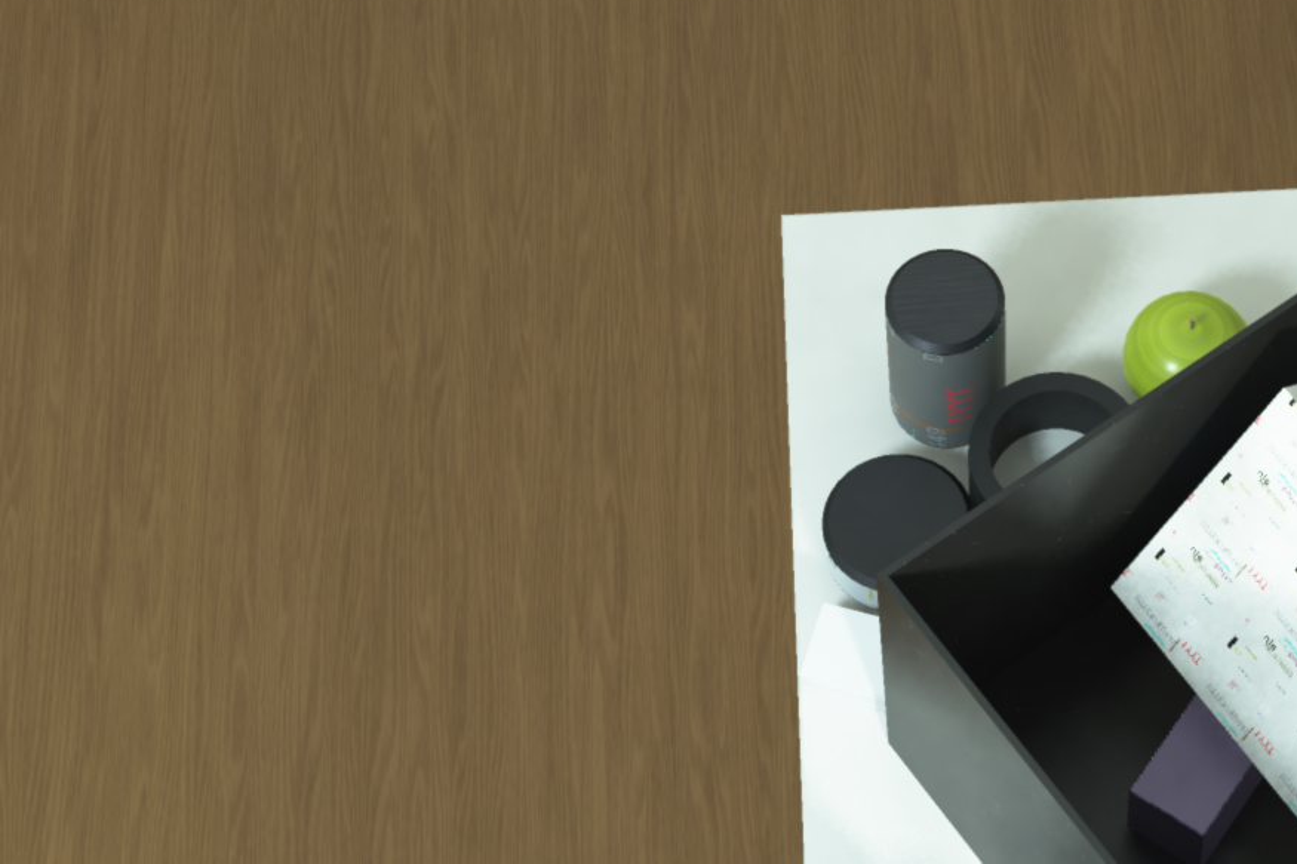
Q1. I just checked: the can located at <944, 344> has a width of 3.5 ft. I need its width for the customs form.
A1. 3.5 ft can't be right. It looks like about 0.2 ft.

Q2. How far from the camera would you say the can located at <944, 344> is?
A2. 7.4 ft

